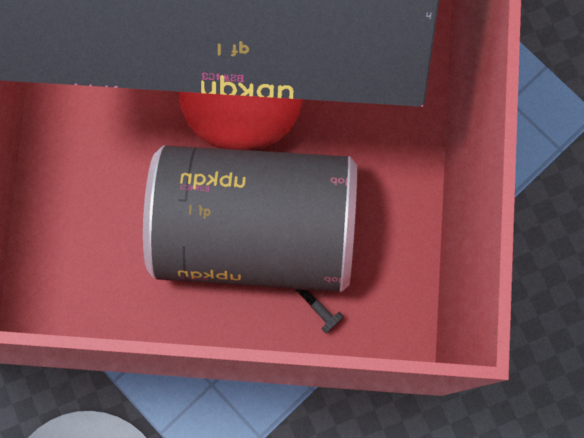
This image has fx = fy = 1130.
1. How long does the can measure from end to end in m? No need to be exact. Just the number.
0.11
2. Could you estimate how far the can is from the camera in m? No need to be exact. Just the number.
0.58
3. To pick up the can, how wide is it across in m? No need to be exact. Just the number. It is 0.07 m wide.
0.07
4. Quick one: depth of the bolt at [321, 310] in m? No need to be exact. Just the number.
0.62
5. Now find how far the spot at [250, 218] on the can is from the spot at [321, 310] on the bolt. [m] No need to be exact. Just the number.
0.08
